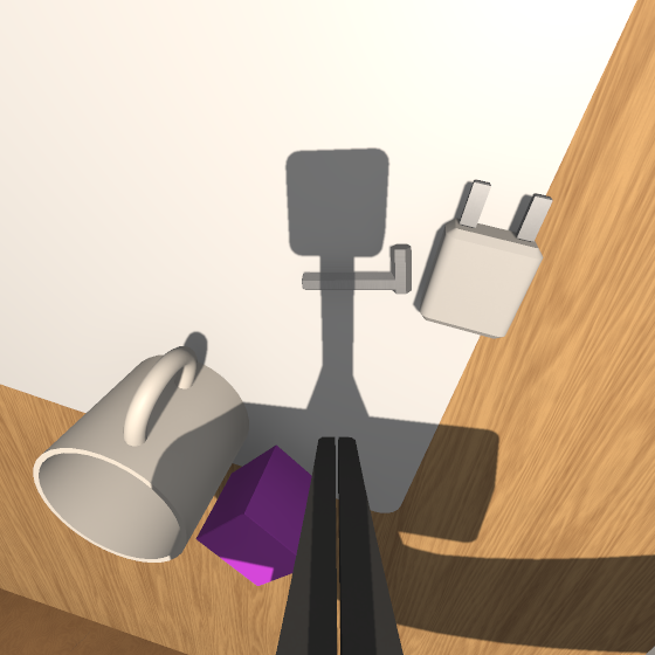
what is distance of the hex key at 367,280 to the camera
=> About 189 mm.
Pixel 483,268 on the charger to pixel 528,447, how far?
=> About 116 mm apart.
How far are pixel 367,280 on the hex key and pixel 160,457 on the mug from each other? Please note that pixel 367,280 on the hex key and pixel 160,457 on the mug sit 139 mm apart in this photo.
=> No need to estimate: it's 139 mm.
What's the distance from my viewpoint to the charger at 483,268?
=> The camera is 176 mm from the charger at 483,268.
